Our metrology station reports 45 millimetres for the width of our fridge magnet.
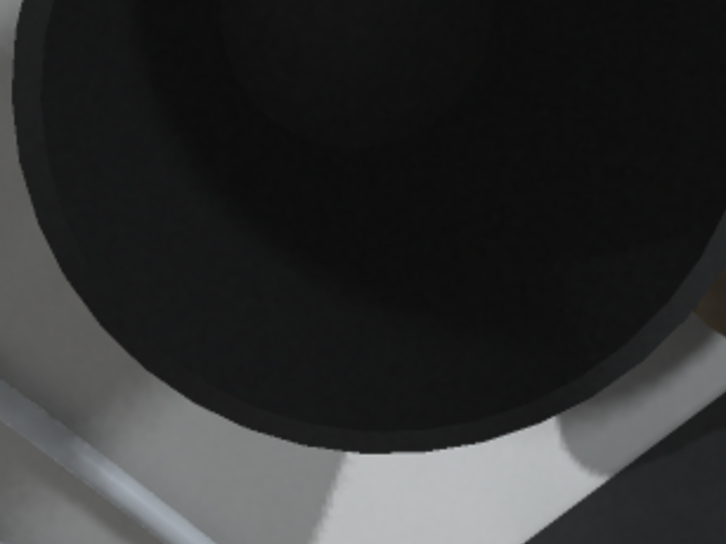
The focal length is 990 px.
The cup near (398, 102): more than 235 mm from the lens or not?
Nope.
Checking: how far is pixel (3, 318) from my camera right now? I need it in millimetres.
203 mm.
